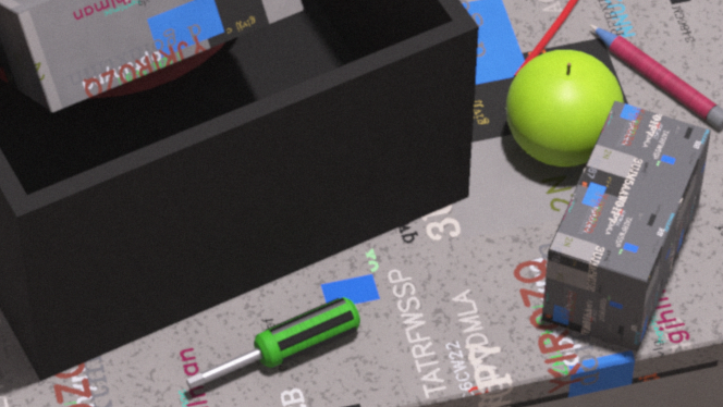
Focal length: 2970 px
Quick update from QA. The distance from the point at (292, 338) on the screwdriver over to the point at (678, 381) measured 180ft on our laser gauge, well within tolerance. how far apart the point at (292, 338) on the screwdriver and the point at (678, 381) It looks closer to 3.2ft, so I'd double-check that 180ft.
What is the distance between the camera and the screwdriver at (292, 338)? Roughly 5.9ft.
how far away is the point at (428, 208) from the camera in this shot Roughly 6.2ft.
